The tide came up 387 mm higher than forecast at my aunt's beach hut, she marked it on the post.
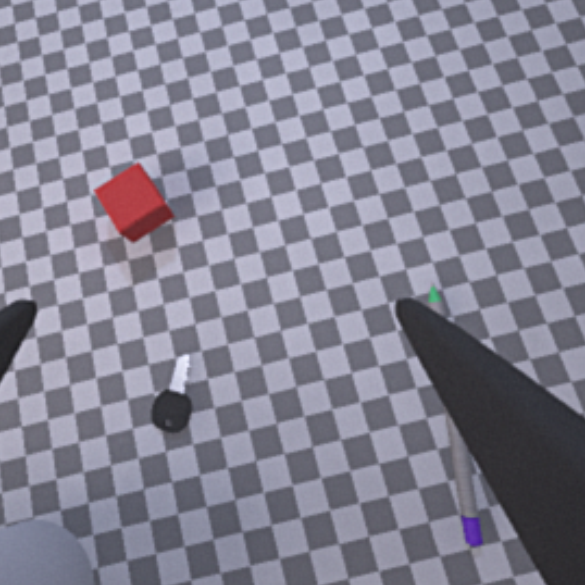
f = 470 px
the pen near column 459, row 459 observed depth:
246 mm.
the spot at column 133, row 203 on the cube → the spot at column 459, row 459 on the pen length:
199 mm.
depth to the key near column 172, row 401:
242 mm.
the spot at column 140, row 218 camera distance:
225 mm.
